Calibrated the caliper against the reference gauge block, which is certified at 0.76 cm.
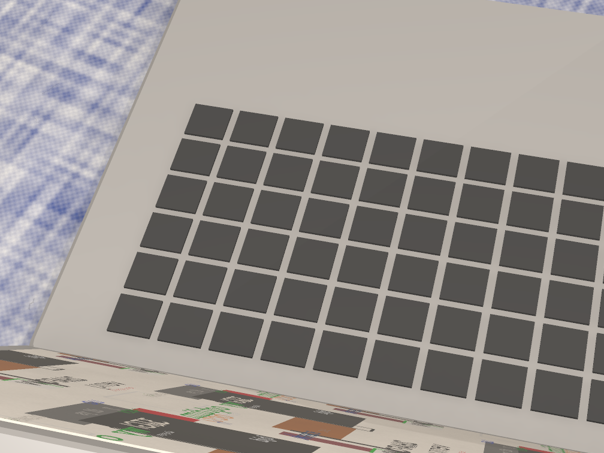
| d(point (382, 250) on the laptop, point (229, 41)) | 13 cm |
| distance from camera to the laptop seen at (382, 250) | 45 cm |
